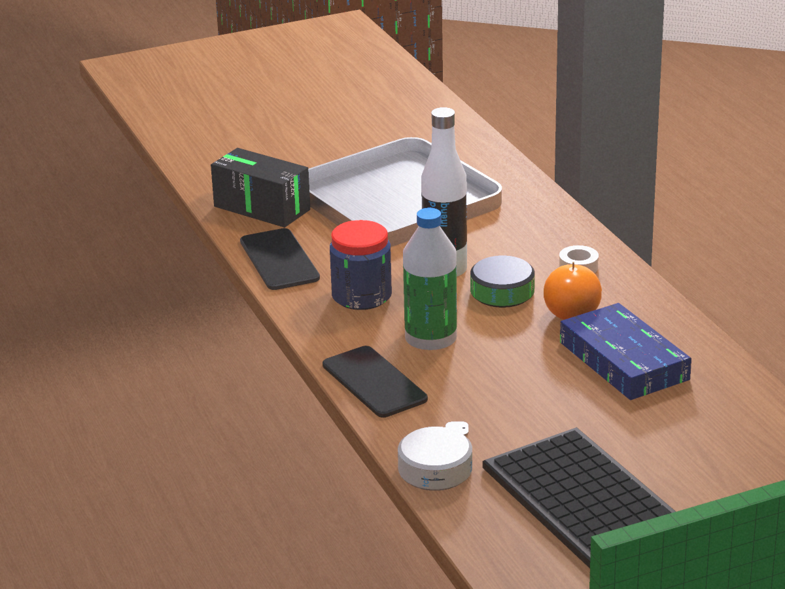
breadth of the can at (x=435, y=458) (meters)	0.08
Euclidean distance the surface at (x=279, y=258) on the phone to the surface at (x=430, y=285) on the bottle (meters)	0.32
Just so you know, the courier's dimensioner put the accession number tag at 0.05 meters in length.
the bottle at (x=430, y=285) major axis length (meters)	0.18
